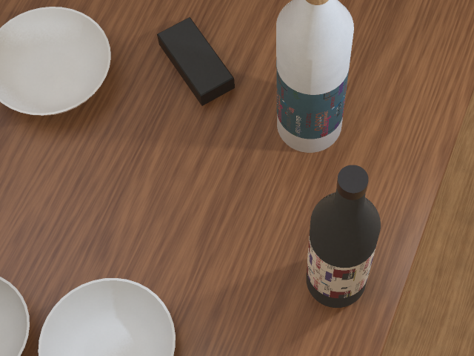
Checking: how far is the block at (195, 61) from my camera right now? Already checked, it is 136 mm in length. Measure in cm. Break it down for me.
Physical span ≈ 13.6 cm (your figure)
Endpoints: (172, 26), (220, 95)
Span in the image = √((220 − 172)² + (95 − 26)²) = 84 px
Focal length ≈ 940 px
Distance = focal length × physical span ÷ span in the image = 940 × 13.6 ÷ 84 = 152.2 cm
